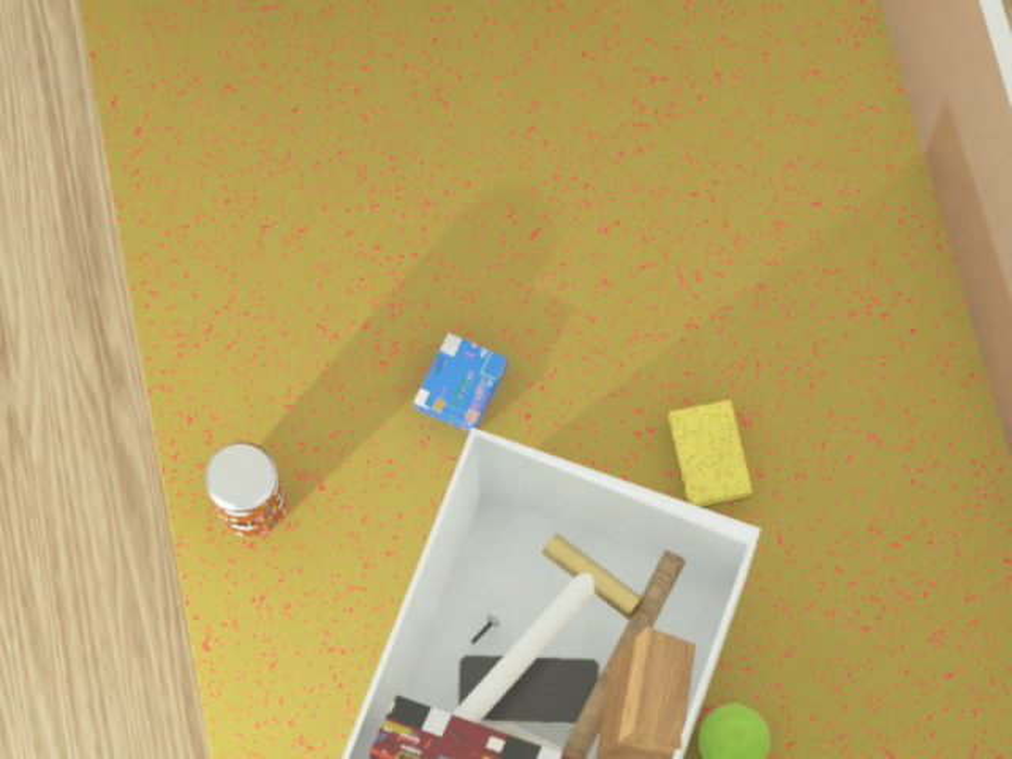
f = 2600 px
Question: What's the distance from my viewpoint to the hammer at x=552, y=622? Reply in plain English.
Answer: It's roughly 256 centimetres from the lens.

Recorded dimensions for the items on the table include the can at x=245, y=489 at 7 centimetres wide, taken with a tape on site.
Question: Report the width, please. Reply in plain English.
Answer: I'll go with the given 7 centimetres.

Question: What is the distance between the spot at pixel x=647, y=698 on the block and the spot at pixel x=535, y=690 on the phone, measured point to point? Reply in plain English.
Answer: I get 20 centimetres.

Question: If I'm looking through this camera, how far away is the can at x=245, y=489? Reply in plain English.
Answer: It's 269 centimetres away.

